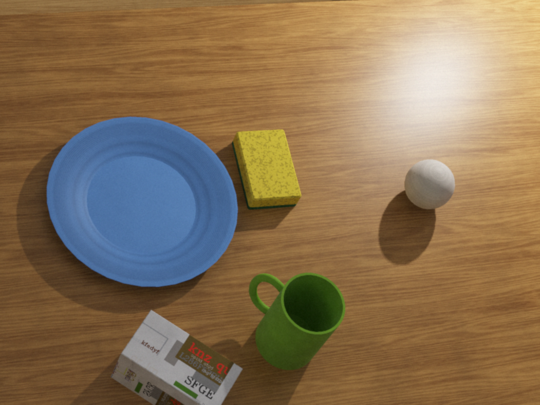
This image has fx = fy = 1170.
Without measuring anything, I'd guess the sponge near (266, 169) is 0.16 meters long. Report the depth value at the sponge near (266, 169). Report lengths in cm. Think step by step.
Physical size ≈ 10.8 cm
Edges: (257, 130), (275, 207)
Apparent size = sqrt((275 - 257)^2 + (207 - 130)^2) = 79 px
Depth = focal length * physical size / apparent size = 1170 * 10.8 / 79 = 159.9 cm
